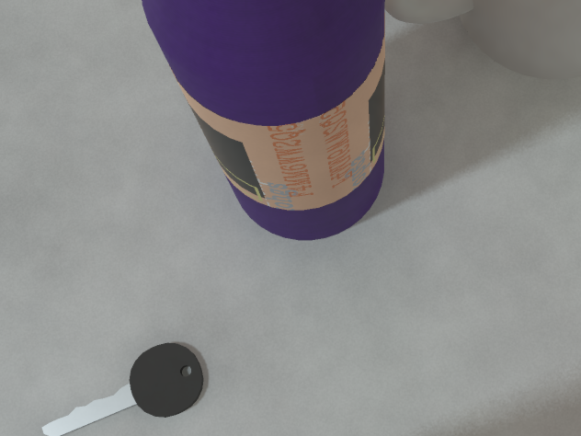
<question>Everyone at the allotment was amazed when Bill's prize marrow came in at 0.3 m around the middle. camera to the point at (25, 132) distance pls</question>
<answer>It's roughly 0.37 m from the lens.</answer>
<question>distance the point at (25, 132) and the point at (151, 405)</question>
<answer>I'd say 0.12 m.</answer>
